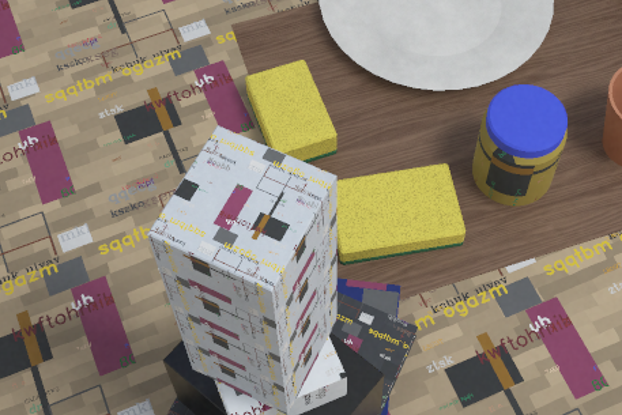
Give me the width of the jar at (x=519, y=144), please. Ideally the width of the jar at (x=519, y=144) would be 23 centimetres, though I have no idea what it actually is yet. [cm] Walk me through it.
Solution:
Depth ≈ 91.4 cm
Edges: (479, 131), (558, 157)
Apparent size = sqrt((558 - 479)^2 + (157 - 131)^2) = 83 px
Focal length ≈ 1070 px
True size = depth * apparent size / focal length = 91.4 * 83 / 1070 = 7.1 cm
